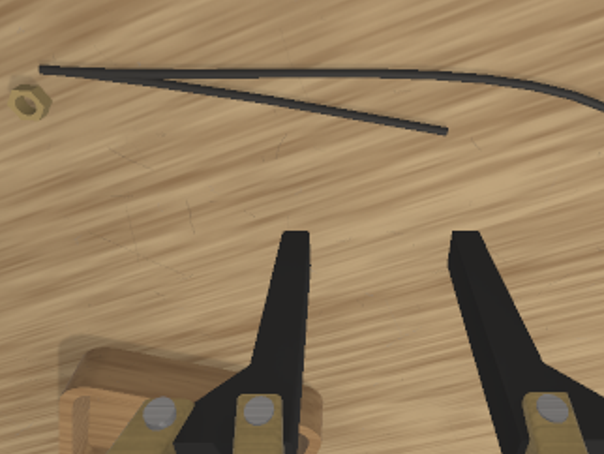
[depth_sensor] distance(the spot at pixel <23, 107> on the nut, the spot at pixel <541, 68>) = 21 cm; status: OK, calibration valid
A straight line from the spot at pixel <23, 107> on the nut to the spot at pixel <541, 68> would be 21 cm long.
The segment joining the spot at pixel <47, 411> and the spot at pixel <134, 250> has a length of 16 cm.
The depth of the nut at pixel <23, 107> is 20 cm.
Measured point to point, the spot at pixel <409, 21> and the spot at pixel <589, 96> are 8 cm apart.
